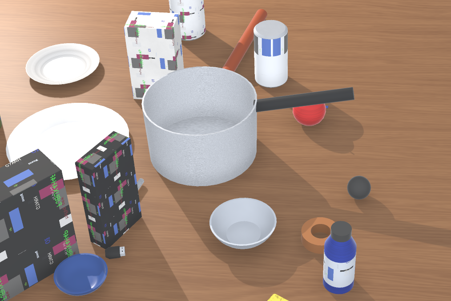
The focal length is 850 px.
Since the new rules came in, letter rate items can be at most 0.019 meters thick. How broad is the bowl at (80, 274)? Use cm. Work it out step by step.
Depth ≈ 130.1 cm
Edge pixels: (55, 283), (107, 265)
Span in pixels = √((107 − 55)² + (283 − 265)²) = 55 px
Physical span = depth × span in pixels / focal length = 130.1 × 55 / 850 = 8.4 cm
